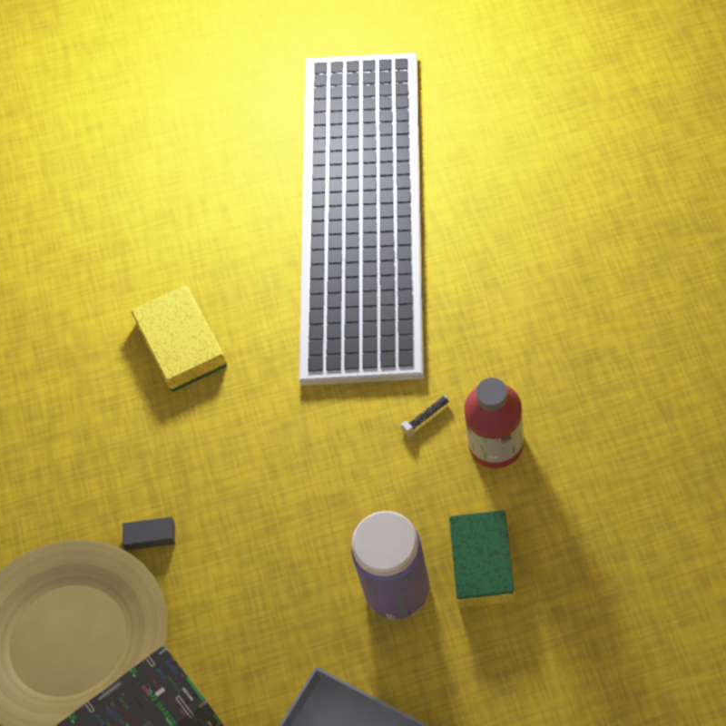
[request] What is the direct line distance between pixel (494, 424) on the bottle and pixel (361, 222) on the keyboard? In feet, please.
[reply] 1.1 feet
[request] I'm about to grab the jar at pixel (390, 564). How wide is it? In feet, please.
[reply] 0.2 feet
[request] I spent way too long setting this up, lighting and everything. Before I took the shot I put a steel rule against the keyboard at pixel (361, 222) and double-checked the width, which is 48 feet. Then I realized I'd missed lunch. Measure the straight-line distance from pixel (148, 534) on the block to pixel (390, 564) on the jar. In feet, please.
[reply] 1 foot
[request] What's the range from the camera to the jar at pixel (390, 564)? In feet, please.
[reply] 4.6 feet
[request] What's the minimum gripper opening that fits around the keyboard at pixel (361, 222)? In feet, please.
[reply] I think there's been a mix-up: it looks like 0.4 feet, not 48 feet.
